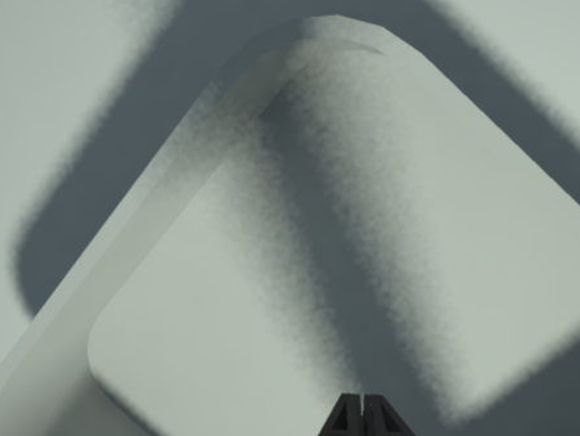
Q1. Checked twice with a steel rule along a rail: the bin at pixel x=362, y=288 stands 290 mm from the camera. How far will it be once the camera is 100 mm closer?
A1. 190 mm.

